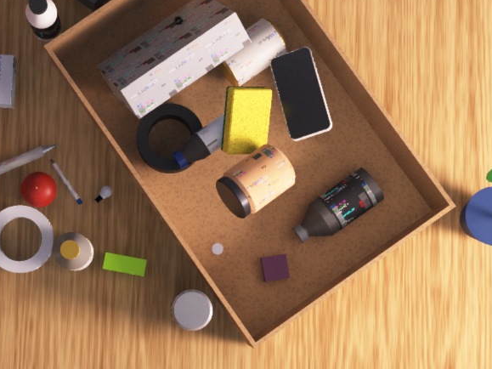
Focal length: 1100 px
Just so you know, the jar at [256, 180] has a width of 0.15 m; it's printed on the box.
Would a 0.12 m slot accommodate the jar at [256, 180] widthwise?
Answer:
No
